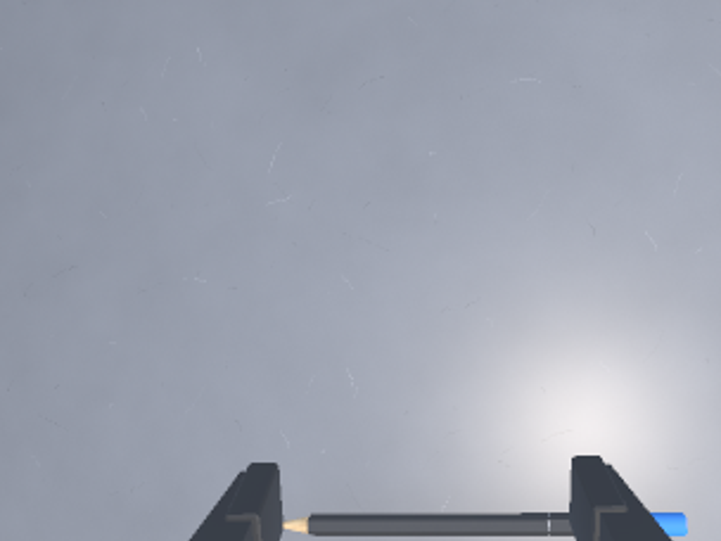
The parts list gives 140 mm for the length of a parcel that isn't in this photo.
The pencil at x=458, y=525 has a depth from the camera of 258 mm.
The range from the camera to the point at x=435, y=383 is 277 mm.
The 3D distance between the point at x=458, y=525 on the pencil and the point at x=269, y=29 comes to 218 mm.
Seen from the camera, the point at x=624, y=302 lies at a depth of 259 mm.
